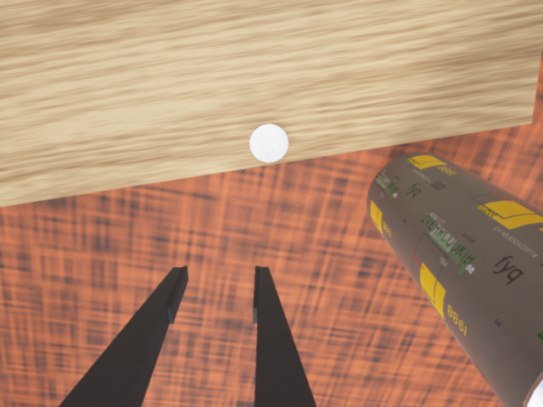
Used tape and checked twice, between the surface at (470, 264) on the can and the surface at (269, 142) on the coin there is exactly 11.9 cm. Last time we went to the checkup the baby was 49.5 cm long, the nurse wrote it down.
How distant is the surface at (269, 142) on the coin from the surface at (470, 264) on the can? 11.9 cm
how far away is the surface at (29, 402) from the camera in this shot 27.2 cm
